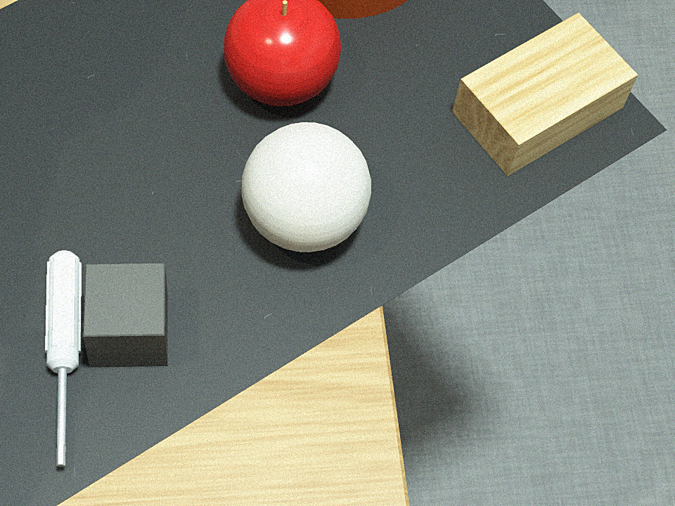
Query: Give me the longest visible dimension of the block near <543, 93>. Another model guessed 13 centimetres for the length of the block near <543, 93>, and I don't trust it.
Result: 8.9 centimetres
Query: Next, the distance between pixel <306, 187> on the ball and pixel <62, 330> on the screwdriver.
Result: 14.1 centimetres
